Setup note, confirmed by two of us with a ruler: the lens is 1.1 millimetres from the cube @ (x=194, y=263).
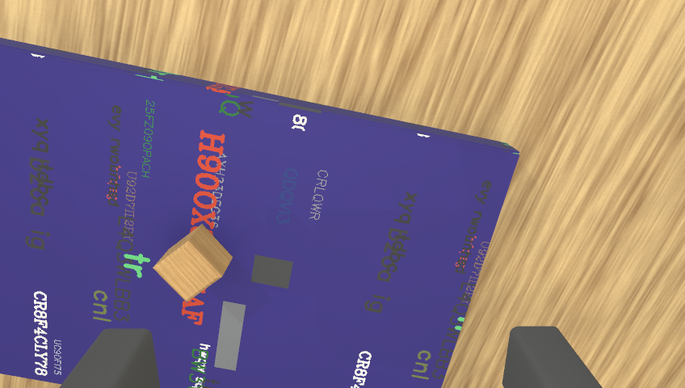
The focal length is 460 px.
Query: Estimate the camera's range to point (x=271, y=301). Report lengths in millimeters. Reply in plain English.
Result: Looks like 219 millimetres.
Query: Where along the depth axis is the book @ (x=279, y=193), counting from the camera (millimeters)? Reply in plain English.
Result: 201 millimetres, roughly.
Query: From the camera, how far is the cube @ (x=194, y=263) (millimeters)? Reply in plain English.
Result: About 190 millimetres, going by the photo. Is 1.1 millimetres a typo?
